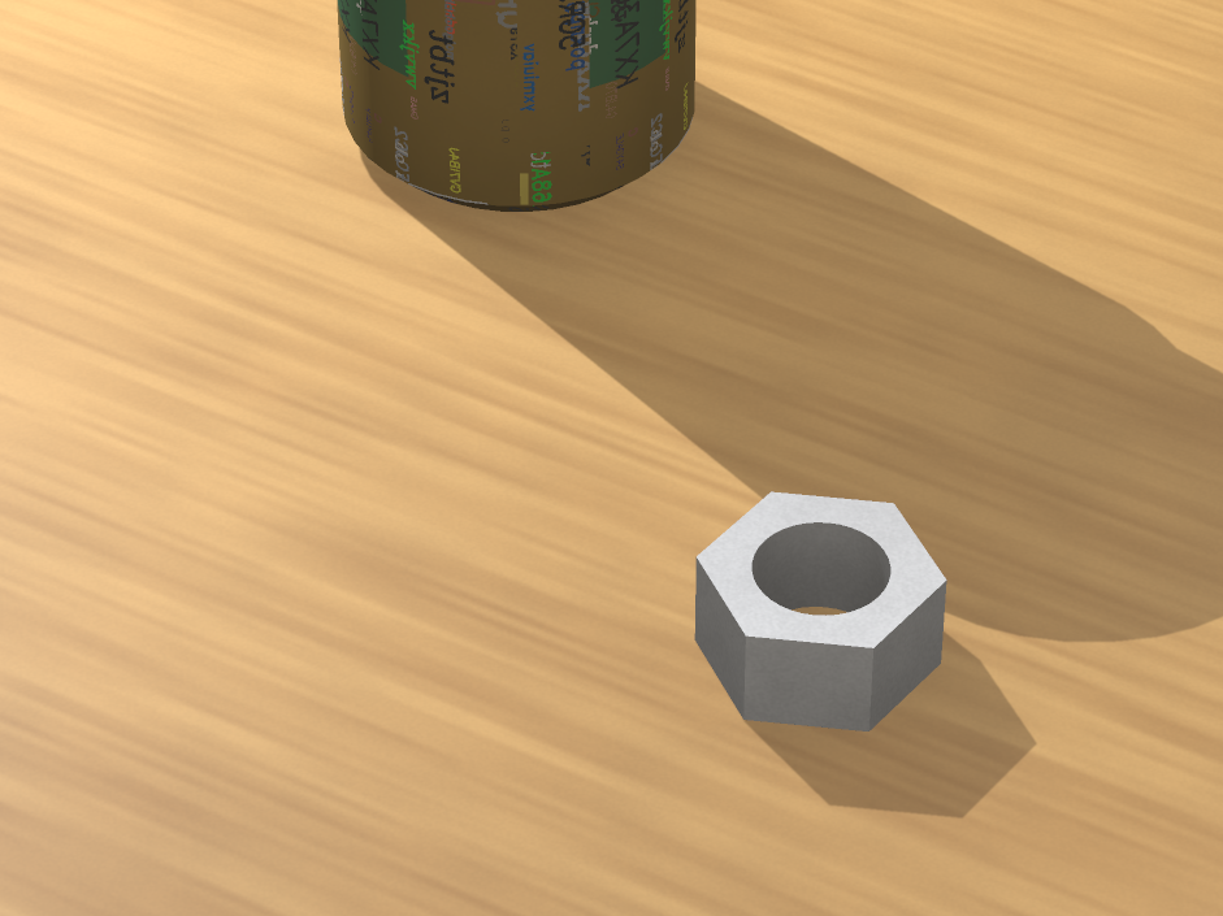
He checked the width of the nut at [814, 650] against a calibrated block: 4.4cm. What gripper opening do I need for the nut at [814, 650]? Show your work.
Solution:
Actual size ≈ 4.4 cm (from the question)
So the width is 4.4 cm.
